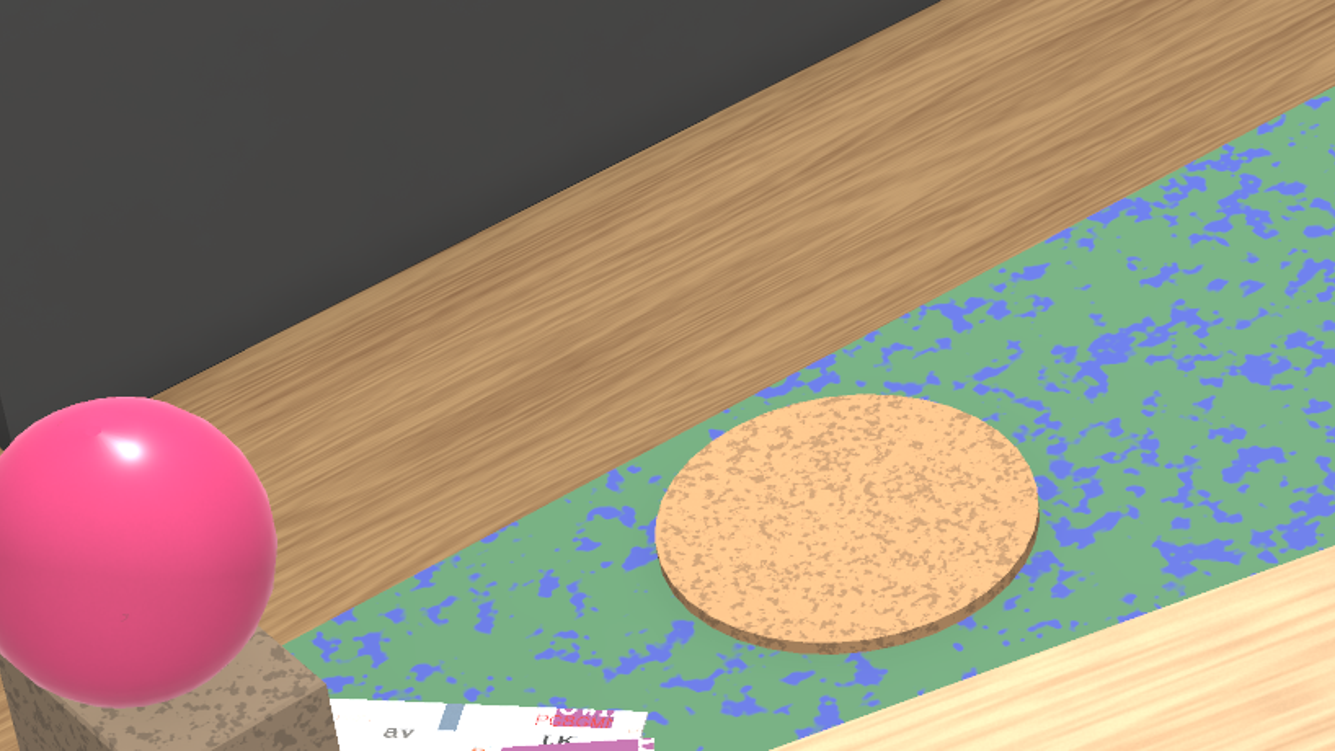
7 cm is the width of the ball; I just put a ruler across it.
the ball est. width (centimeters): 7
